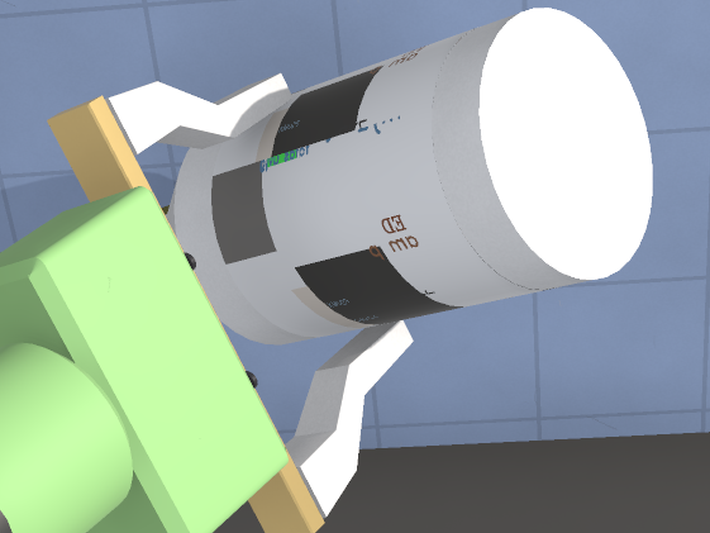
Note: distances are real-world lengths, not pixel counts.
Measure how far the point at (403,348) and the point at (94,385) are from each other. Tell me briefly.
Just about 12.2 cm.

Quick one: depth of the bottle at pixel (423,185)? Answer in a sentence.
Its depth is about 42.7 cm.

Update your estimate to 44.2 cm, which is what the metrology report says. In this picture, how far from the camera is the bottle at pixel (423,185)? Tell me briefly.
Using the given value, 44.2 cm.

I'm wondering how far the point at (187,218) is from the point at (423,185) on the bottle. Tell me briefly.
Straight line: 9 cm.

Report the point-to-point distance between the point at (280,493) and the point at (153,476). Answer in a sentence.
It comes to 5.5 cm.

